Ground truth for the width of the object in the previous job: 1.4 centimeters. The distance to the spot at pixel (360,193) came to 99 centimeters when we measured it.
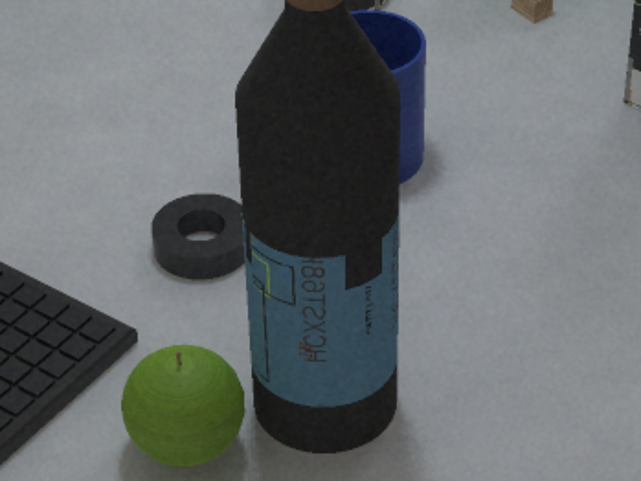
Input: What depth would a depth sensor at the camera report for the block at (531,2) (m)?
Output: 1.429 m
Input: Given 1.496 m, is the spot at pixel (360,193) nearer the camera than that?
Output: yes
